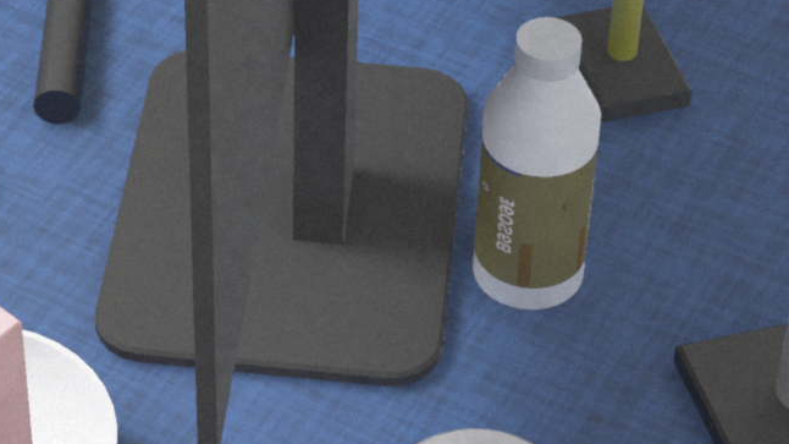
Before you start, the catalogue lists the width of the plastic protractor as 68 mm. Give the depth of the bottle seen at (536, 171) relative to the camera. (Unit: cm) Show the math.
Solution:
Actual size ≈ 5.4 cm
Opposite edges: (480, 158), (594, 168)
Apparent size = √((594 − 480)² + (168 − 158)²) = 114 px
Focal length ≈ 2710 px
Depth = focal length × actual size ÷ apparent size = 2710 × 5.4 ÷ 114 = 128.4 cm
